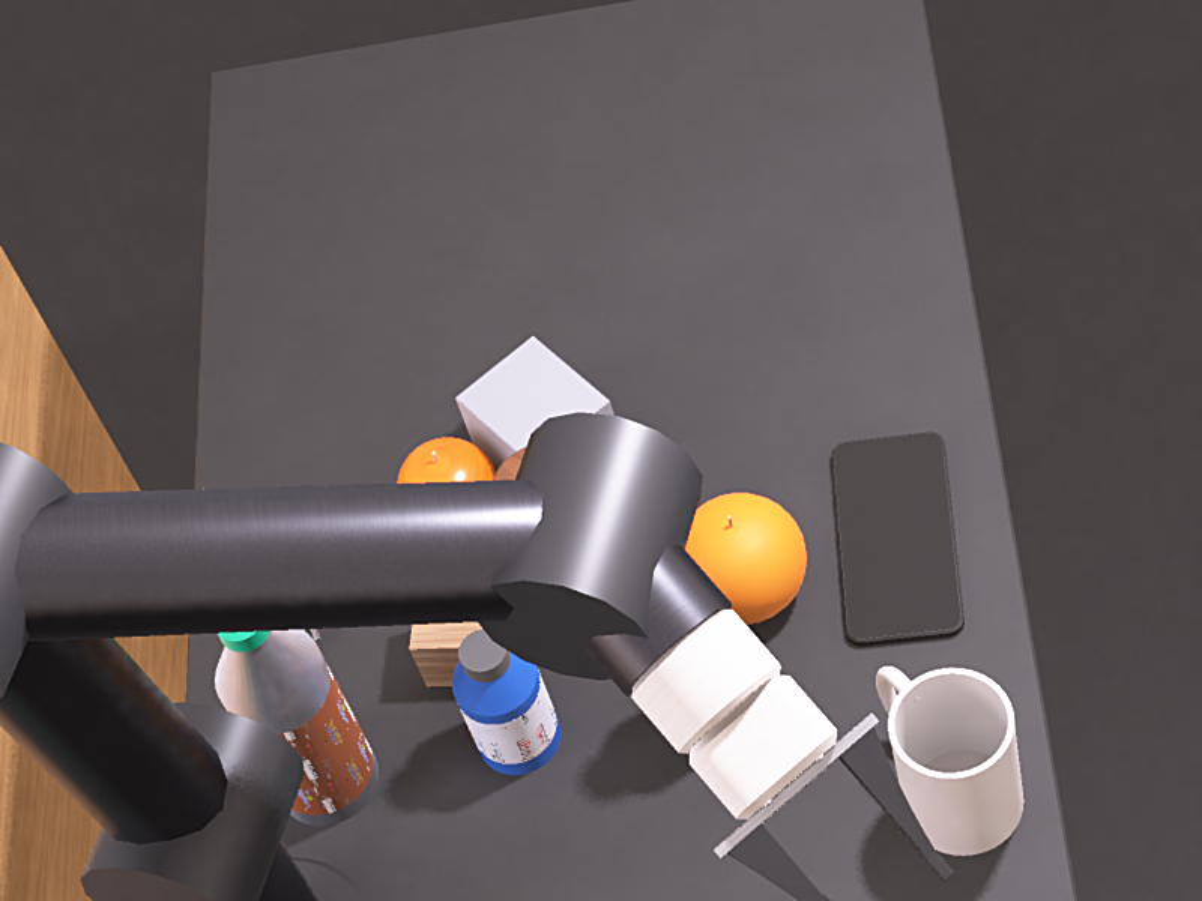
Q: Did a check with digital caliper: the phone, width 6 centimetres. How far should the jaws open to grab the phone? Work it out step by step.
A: Actual size ≈ 6.0 cm (as stated)
So the width is 6.0 cm.
